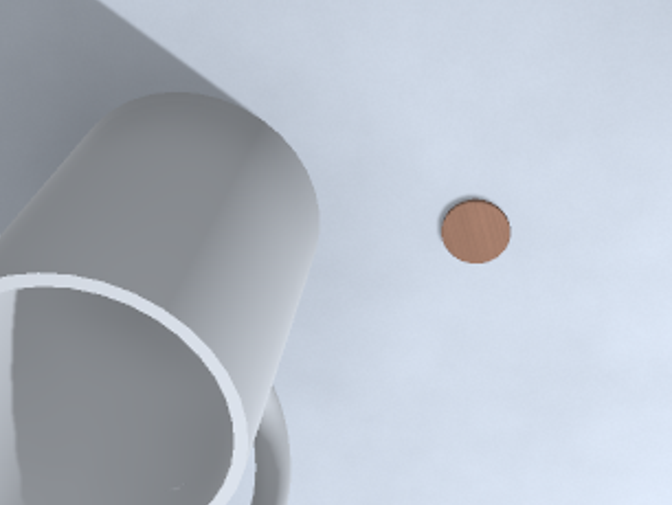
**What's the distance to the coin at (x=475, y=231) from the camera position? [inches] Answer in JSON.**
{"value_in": 12.6}

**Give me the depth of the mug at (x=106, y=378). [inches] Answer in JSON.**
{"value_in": 12.2}

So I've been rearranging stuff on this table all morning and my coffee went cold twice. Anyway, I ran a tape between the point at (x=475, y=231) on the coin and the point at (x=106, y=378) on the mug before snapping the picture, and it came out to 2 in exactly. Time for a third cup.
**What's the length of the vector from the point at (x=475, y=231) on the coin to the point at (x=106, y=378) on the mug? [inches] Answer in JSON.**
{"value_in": 2}

